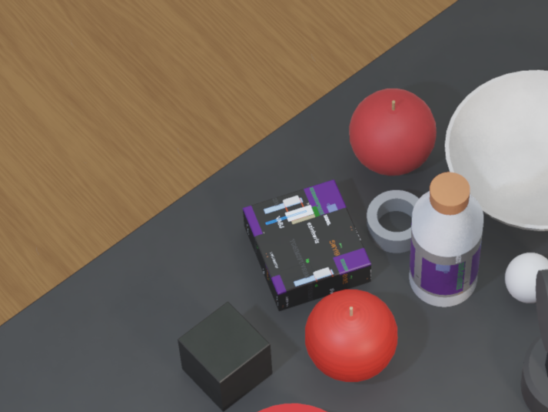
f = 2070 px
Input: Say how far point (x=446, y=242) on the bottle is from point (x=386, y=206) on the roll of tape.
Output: around 0.13 meters
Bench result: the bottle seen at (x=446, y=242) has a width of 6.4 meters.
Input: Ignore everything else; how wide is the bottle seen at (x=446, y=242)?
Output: 6.4 meters can't be right. It looks like about 0.05 meters.
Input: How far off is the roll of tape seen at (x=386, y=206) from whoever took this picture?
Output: around 1.68 meters
